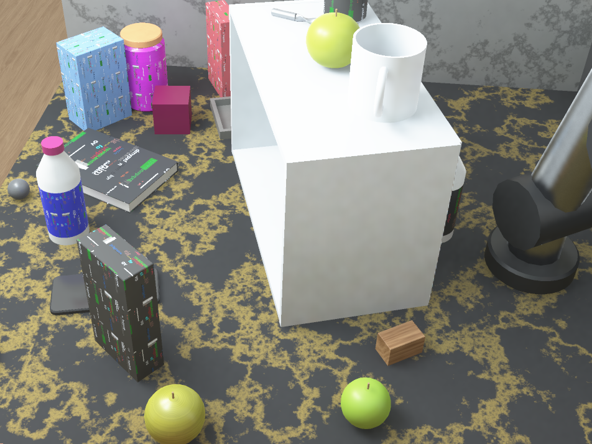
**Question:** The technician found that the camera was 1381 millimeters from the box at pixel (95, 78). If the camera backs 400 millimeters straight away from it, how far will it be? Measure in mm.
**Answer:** 1781

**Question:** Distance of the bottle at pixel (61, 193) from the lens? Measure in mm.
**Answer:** 1137

